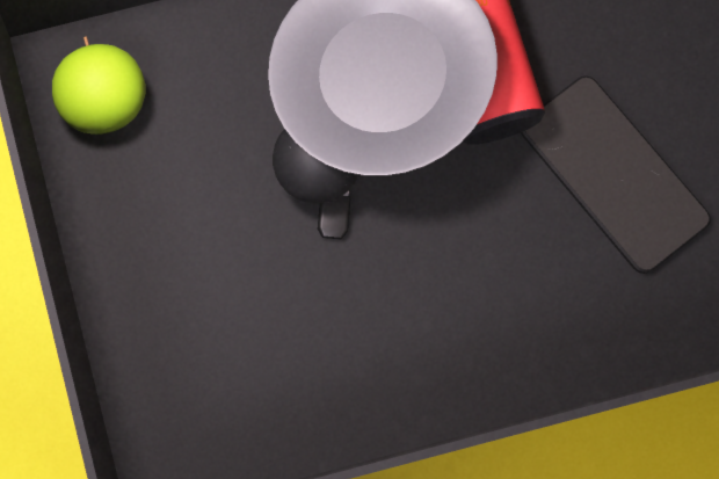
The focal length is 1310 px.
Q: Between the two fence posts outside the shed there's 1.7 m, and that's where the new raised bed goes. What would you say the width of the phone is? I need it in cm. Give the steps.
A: Depth ~ 101.0 cm
Endpoints: (580, 203), (650, 144)
Apparent span = sqrt((650 - 580)**2 + (203 - 144)**2) = 92 px
True span = depth * apparent span / focal length = 101.0 * 92 / 1310 = 7.1 cm
